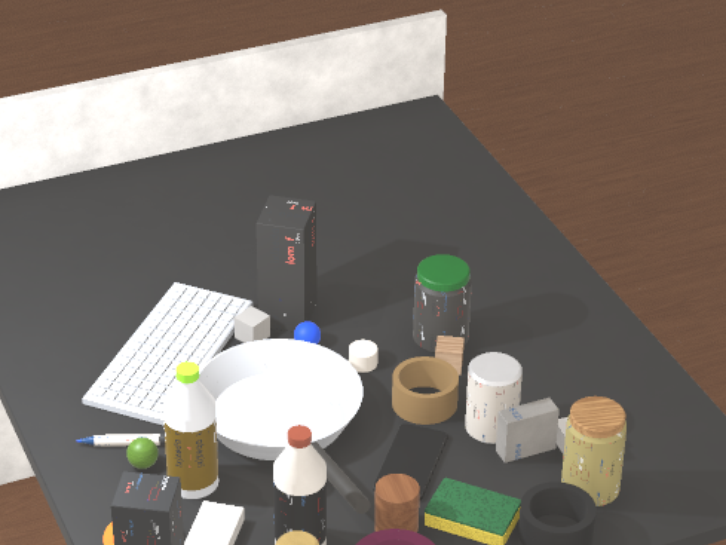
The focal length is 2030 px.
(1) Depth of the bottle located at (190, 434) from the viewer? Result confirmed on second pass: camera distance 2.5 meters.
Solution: 2.5 meters.
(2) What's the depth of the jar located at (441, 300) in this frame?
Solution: 2.75 meters.
